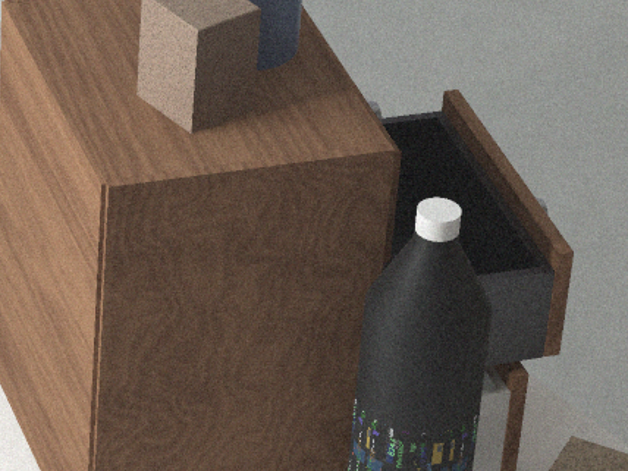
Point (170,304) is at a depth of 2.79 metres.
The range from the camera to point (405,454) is 2.81 metres.
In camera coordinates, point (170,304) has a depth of 2.79 metres.
